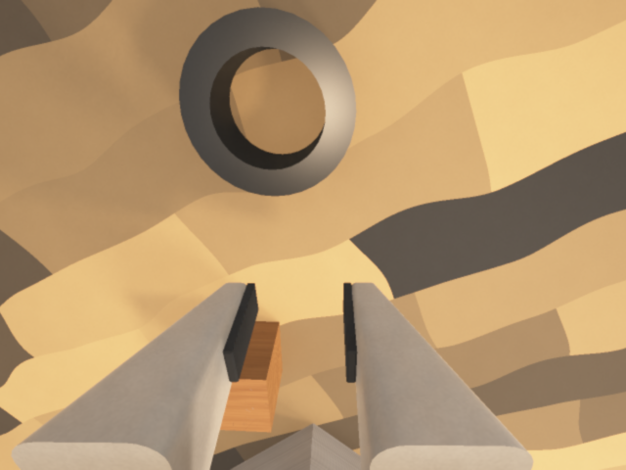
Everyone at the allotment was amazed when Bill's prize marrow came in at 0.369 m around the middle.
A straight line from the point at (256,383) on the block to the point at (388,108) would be 0.108 m long.
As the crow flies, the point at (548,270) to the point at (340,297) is 0.084 m.
